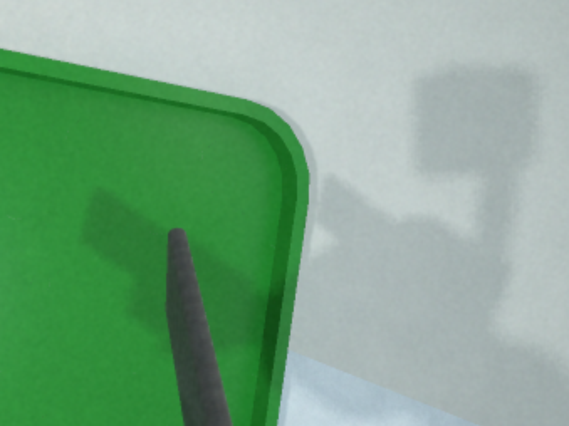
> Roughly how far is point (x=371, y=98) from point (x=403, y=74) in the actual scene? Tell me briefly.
Straight-line distance, point (x=371, y=98) to point (x=403, y=74): 0.02 m.
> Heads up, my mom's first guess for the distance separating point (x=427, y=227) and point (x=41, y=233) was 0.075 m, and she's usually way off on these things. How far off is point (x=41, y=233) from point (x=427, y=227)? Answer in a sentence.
Point (x=427, y=227) and point (x=41, y=233) are 0.178 m apart.
